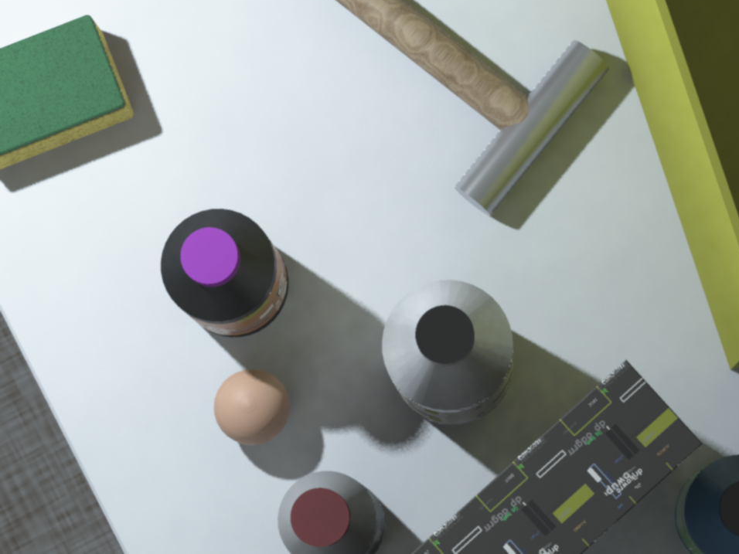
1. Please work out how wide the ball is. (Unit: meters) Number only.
0.04
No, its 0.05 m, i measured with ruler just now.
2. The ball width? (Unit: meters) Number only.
0.05
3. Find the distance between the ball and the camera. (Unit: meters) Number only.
1.69
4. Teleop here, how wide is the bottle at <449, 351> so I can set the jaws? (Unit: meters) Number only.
0.08
